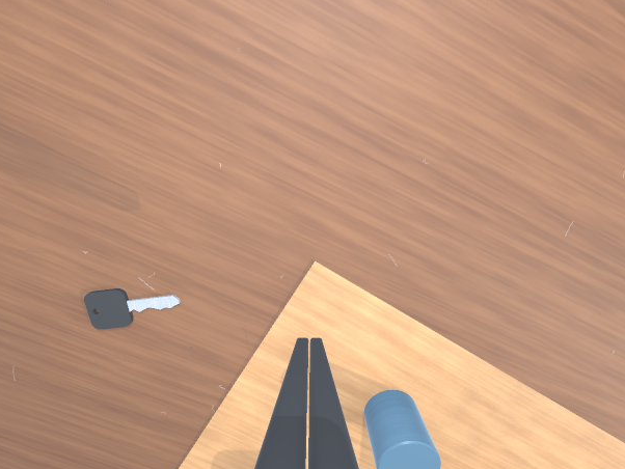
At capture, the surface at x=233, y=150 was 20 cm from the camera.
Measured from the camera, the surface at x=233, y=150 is 20 cm away.
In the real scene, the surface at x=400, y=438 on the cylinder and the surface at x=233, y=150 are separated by 23 cm, point to point.
